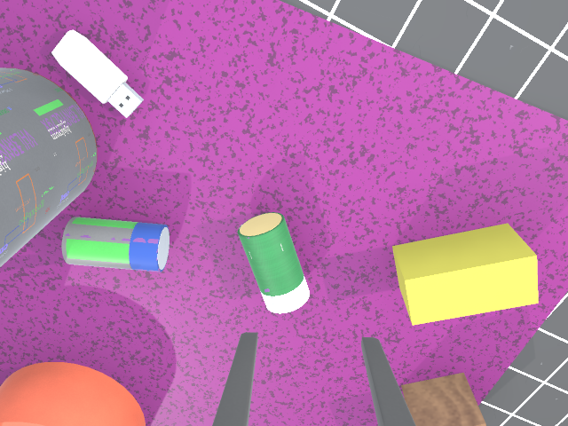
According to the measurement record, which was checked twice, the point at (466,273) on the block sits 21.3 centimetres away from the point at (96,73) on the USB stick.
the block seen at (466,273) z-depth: 24.1 centimetres.
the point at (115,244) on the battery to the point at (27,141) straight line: 7.7 centimetres.
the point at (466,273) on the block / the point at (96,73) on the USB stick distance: 21.3 centimetres.
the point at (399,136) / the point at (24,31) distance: 19.8 centimetres.
